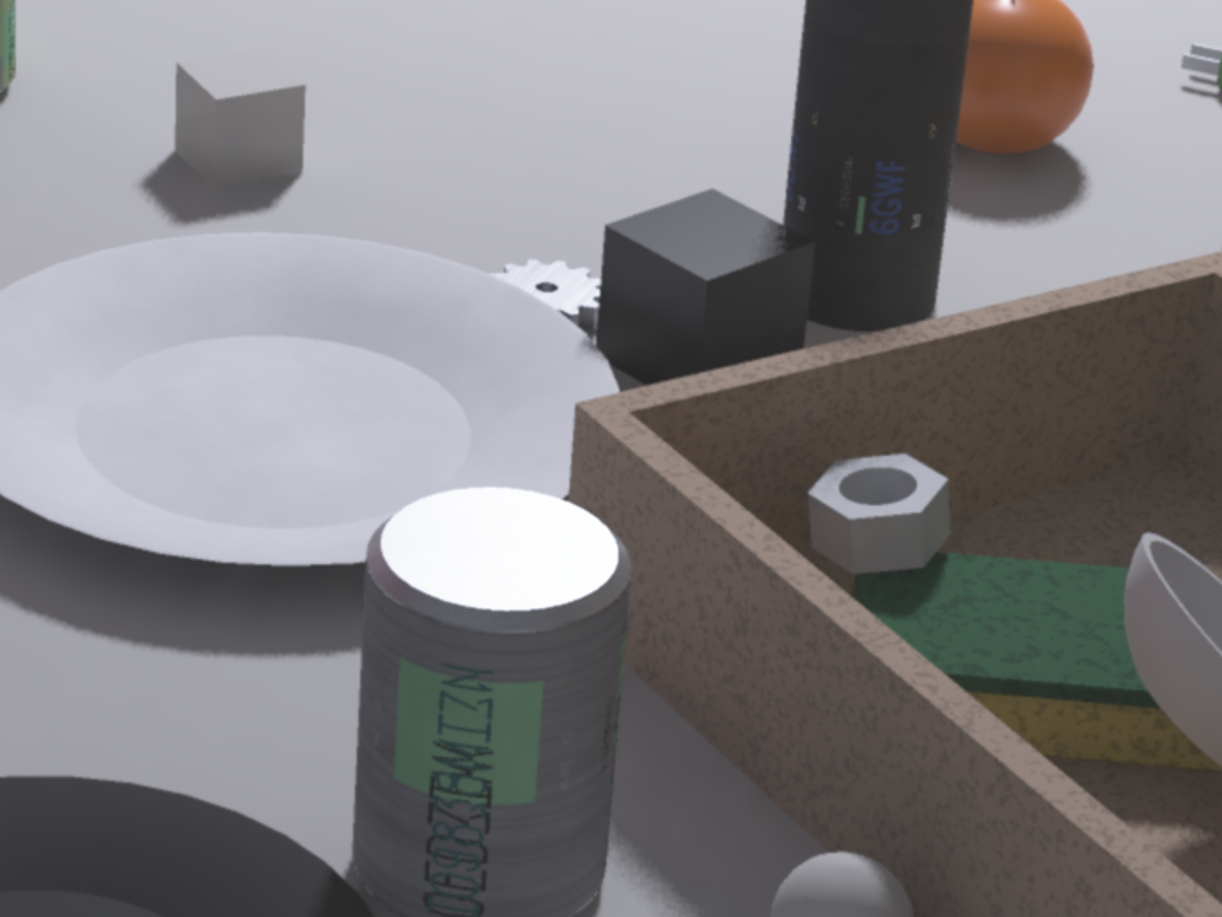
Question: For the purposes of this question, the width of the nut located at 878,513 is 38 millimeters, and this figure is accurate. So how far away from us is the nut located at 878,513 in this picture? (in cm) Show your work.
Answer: Physical size = 3.8 cm (your figure)
Edges: (811, 520), (948, 507)
Apparent size = sqrt((948 - 811)^2 + (520 - 507)^2) = 138 px
Focal length ≈ 3930 px
Depth = focal length * physical size / apparent size = 3930 * 3.8 / 138 = 108.2 cm
